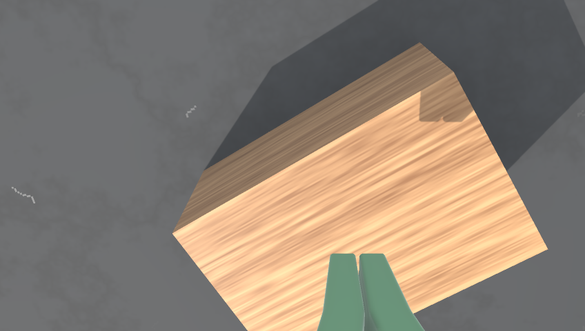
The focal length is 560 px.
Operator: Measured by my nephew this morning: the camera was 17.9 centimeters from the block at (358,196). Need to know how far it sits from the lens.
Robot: 17.9 centimeters
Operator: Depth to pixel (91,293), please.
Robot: 26.3 centimeters
